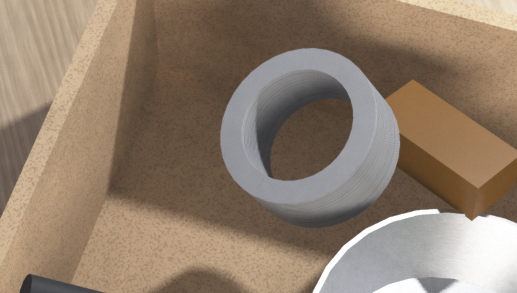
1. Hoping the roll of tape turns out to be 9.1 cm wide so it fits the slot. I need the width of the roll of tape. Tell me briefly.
Close to 11.6 cm.
